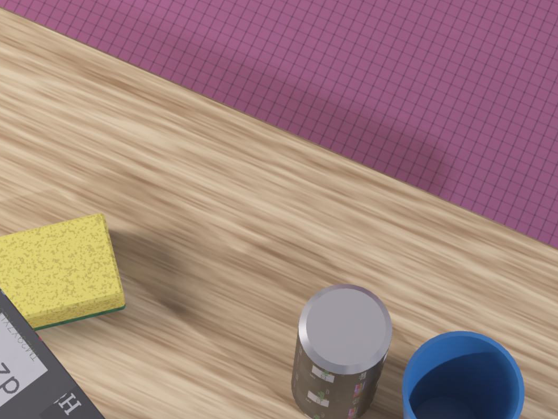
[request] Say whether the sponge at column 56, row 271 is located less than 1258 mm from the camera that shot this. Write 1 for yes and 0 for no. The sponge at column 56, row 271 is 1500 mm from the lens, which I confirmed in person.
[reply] 0
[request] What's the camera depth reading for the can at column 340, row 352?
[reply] 1352 mm
